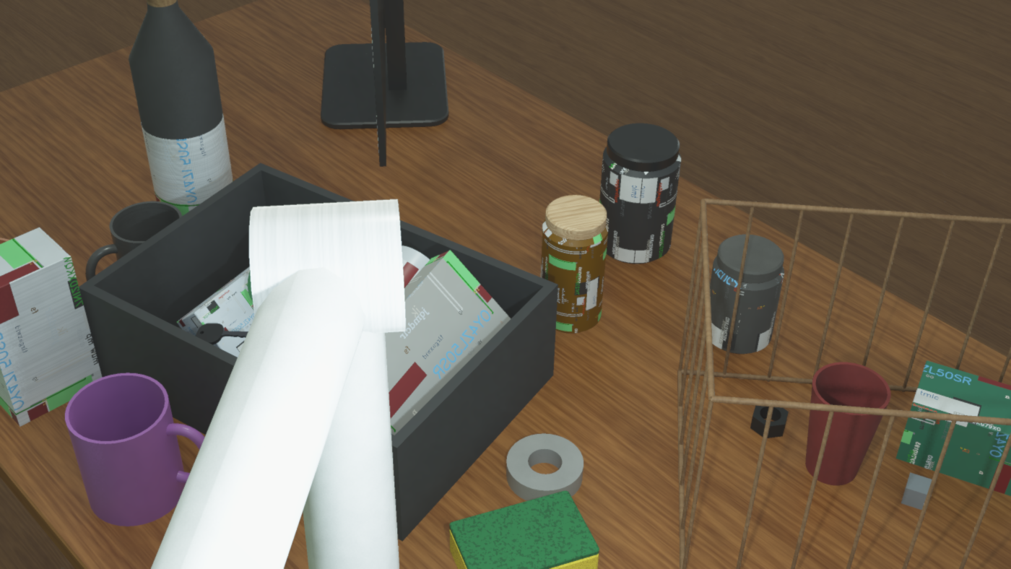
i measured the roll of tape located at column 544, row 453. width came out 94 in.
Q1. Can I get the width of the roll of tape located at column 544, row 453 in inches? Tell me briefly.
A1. 94 in can't be right. It looks like about 2.8 in.

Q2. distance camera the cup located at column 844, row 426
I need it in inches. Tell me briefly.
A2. 43.9 in.

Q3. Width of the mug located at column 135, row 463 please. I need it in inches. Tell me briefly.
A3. My estimate is 4.1 in.

